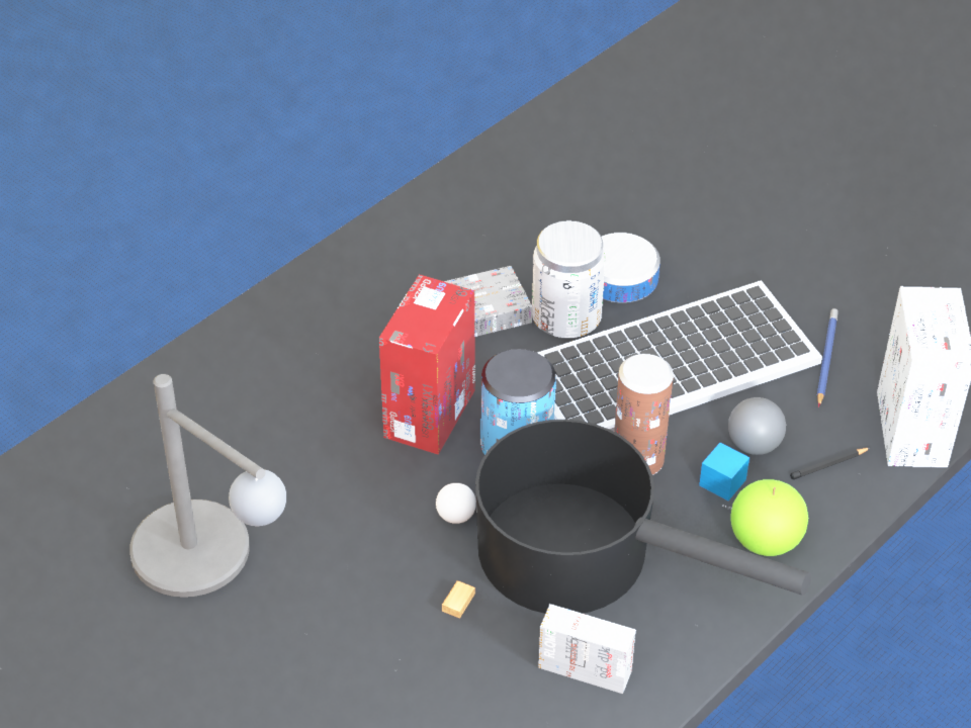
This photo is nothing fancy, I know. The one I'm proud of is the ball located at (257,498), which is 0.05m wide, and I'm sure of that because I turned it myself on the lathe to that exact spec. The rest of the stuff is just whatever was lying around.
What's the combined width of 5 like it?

0.25m.

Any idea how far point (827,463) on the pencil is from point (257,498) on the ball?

0.66m.

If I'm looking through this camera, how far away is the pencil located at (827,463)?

2.07m.

